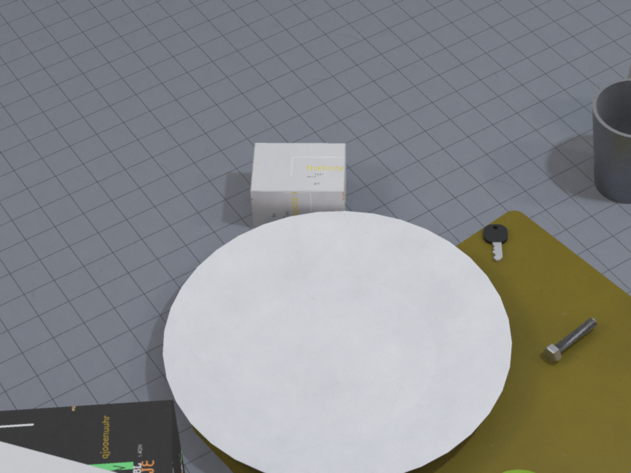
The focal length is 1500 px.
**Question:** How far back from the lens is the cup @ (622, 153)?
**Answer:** 1.18 metres

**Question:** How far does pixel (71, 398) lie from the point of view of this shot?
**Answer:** 1.111 metres

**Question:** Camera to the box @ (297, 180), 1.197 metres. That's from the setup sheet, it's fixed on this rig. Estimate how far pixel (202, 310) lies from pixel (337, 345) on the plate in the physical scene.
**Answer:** 0.106 metres

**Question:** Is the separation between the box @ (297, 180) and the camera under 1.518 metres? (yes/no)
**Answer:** yes

